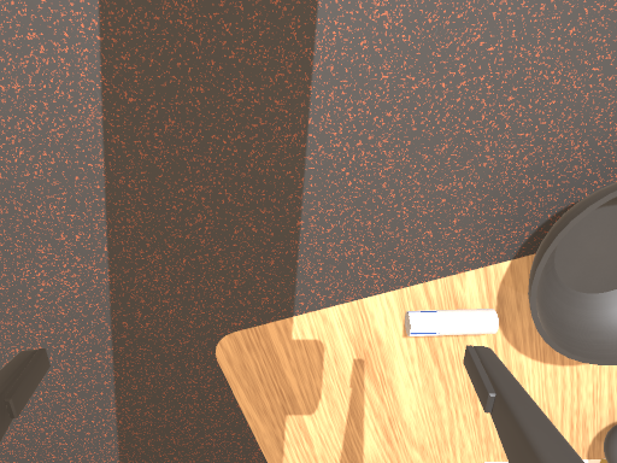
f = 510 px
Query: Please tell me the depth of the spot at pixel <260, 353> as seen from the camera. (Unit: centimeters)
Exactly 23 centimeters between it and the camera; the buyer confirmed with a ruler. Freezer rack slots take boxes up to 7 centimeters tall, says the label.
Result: That's 23 centimeters.
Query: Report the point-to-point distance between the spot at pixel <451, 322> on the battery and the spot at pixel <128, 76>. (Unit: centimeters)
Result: It comes to 16 centimeters.
